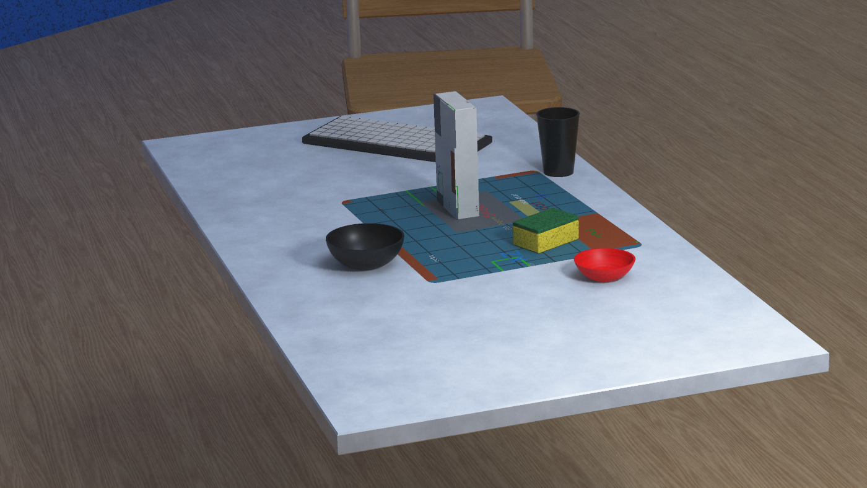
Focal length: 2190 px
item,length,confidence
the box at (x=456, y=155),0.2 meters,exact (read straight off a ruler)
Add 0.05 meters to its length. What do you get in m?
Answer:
Going by the figure you gave, it's 0.25 meters.
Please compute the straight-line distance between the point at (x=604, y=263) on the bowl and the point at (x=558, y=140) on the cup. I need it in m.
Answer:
0.42 meters
